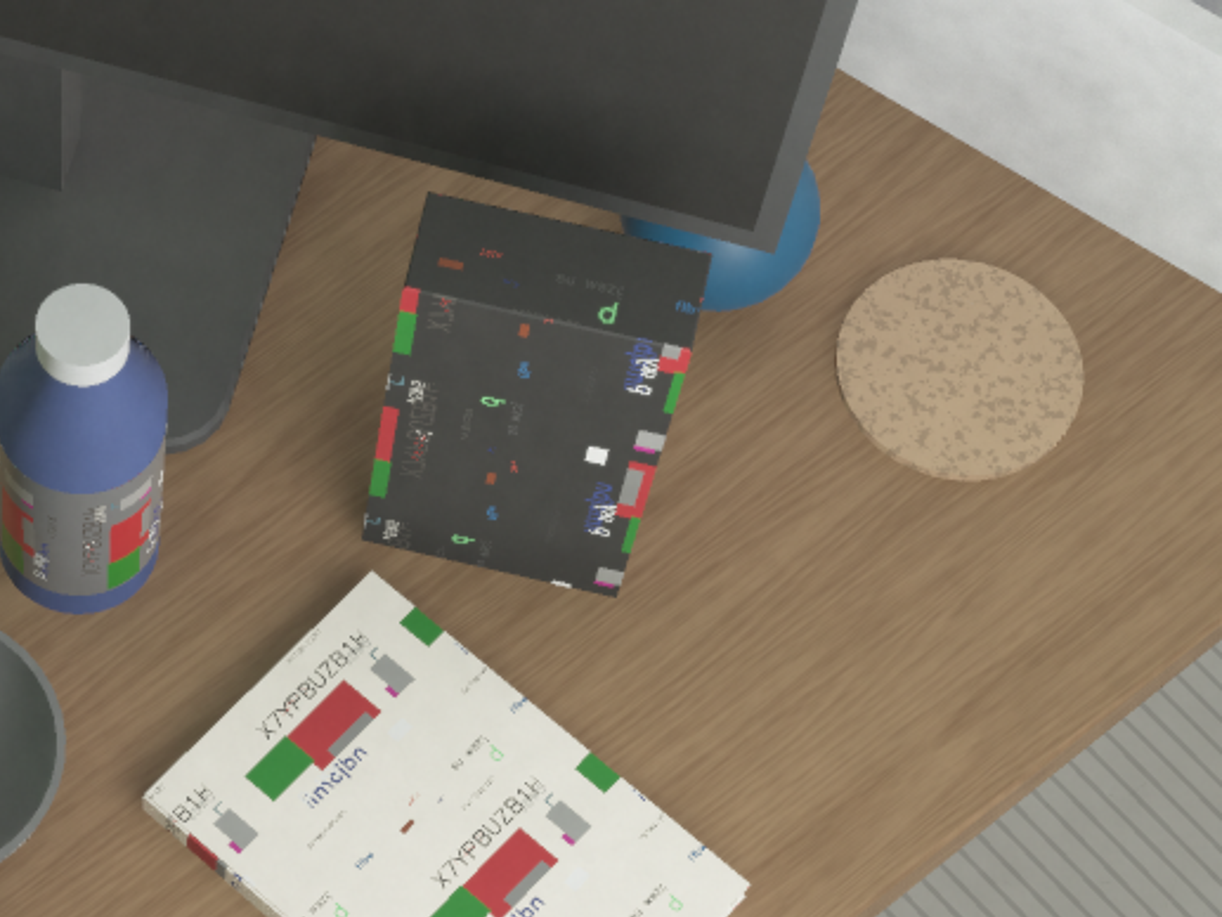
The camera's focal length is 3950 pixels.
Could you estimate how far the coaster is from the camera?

Roughly 1.42 m.

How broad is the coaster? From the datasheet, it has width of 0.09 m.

The answer is 0.09 m.

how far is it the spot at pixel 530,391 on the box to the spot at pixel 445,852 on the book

It comes to 0.17 m.

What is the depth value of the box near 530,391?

Depth: 1.29 m.

